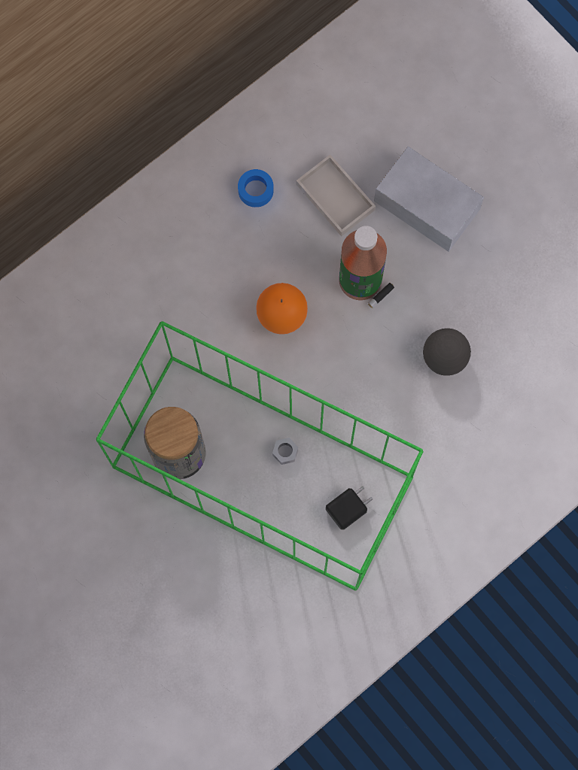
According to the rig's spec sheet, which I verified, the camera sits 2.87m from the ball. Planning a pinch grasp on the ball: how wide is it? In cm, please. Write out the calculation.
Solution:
Depth = 287.0 cm (given)
Opposite edges: (430, 368), (463, 335)
Apparent size = sqrt((463 - 430)^2 + (368 - 335)^2) = 47 px
Focal length ≈ 1590 px
Physical size = depth * apparent size / focal length = 287.0 * 47 / 1590 = 8.5 cm
